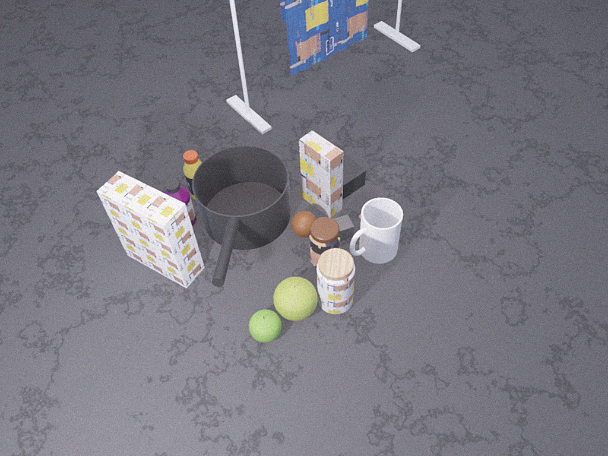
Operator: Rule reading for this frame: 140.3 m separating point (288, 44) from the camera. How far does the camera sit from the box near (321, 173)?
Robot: 118.3 centimetres
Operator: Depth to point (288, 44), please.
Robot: About 140.3 centimetres, going by the photo. Is 140.3 m a typo?
